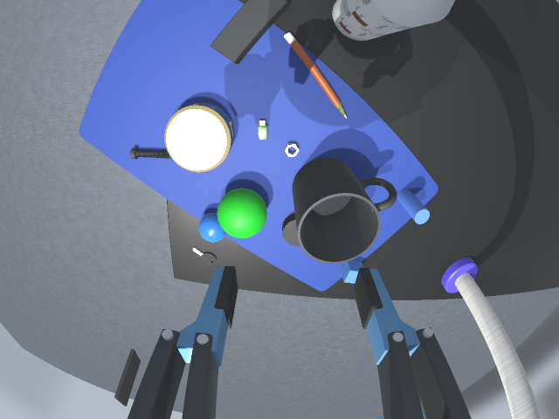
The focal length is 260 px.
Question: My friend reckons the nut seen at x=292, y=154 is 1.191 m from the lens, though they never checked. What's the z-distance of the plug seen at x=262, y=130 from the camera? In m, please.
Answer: about 0.309 m

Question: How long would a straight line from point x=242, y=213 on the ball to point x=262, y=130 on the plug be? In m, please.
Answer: about 0.106 m

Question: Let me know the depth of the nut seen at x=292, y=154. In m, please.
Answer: about 0.325 m

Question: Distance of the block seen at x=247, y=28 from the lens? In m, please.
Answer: about 0.219 m

